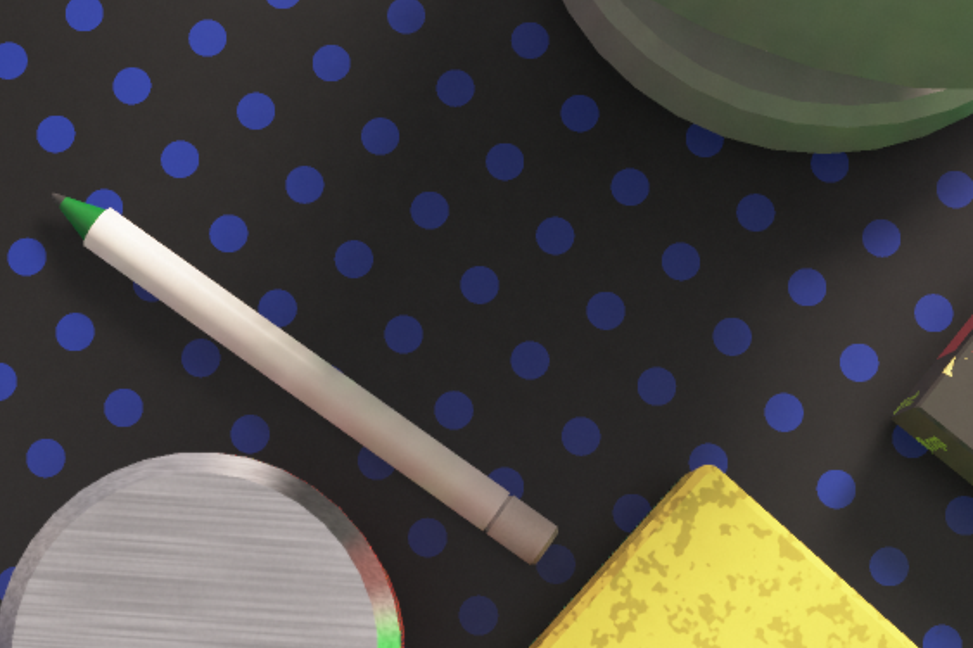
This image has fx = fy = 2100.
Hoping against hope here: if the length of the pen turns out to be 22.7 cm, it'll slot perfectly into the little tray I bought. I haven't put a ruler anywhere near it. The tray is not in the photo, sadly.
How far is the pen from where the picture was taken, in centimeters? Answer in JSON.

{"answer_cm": 48.3}

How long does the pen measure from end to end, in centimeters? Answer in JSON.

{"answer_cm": 14.2}

